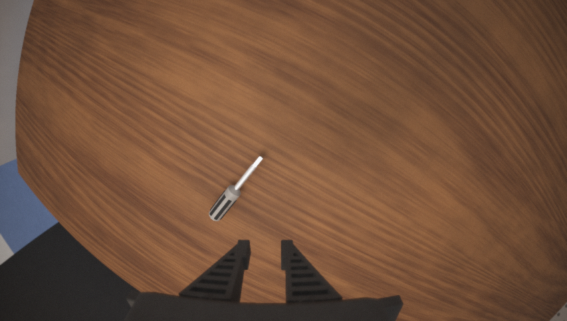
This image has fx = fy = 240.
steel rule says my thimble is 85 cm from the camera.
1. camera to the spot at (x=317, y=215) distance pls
20.8 cm
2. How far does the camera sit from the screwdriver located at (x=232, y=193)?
19.8 cm
